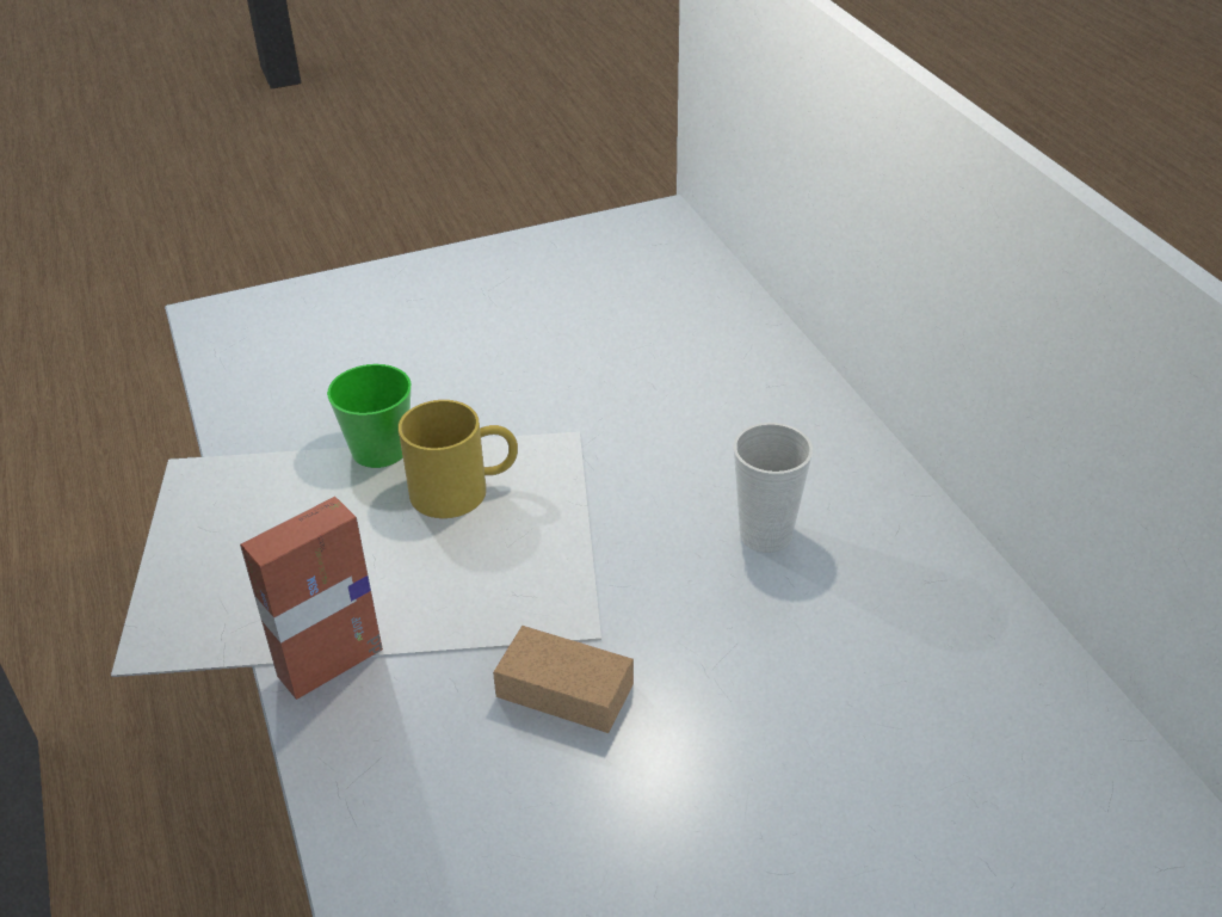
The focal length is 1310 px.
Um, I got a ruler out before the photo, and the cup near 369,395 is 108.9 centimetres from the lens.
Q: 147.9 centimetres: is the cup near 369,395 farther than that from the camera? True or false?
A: False.
